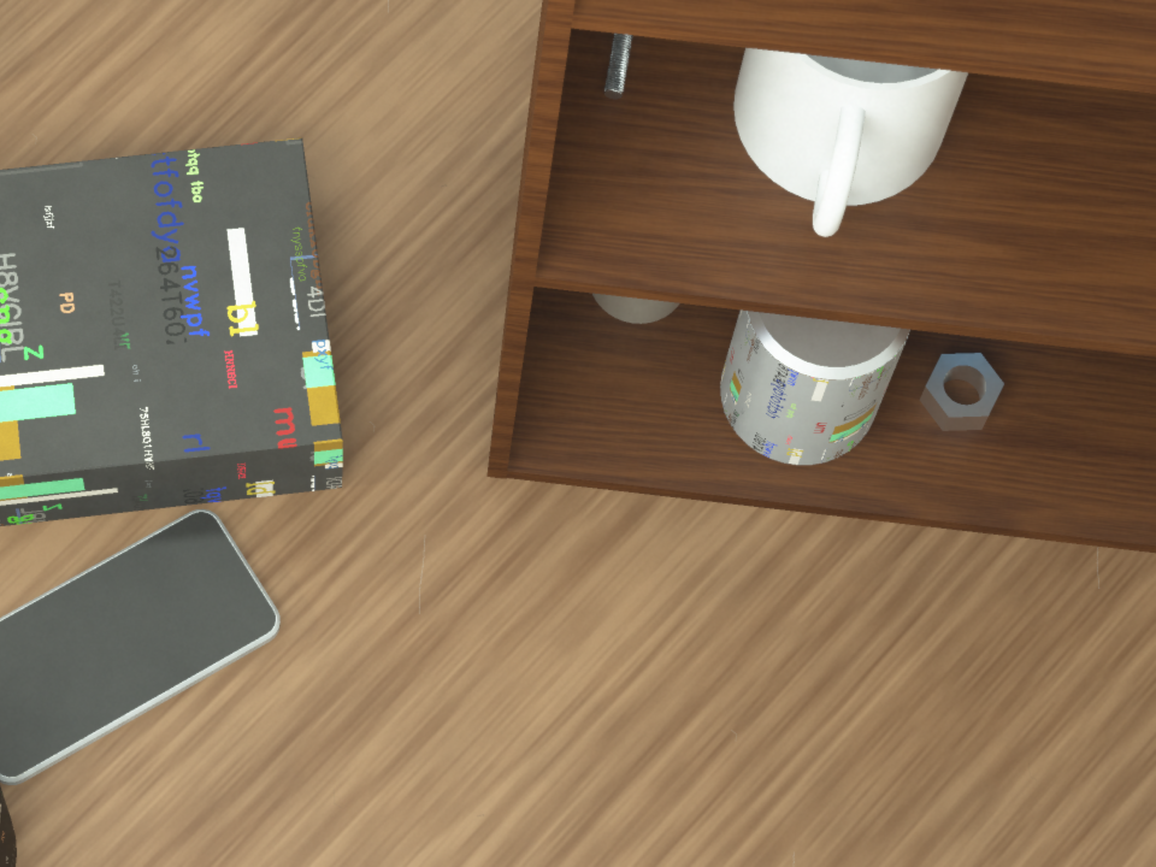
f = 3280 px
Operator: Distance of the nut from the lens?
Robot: approx. 154 cm
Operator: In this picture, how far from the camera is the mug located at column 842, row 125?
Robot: approx. 126 cm
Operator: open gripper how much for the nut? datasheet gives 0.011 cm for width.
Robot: I think there's been a mix-up: it looks like 3 cm, not 0.011 cm.
